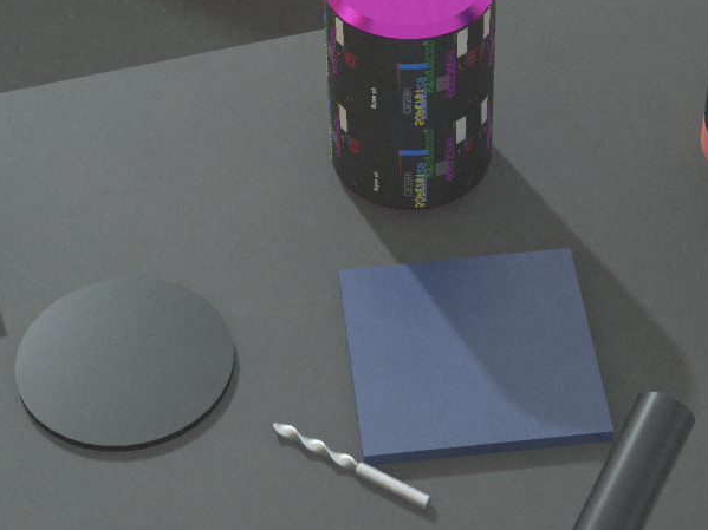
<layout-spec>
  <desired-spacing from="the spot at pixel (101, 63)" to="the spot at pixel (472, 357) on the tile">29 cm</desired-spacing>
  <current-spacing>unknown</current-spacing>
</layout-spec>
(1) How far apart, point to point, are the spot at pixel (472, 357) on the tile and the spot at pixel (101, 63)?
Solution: Roughly 128.8 cm.
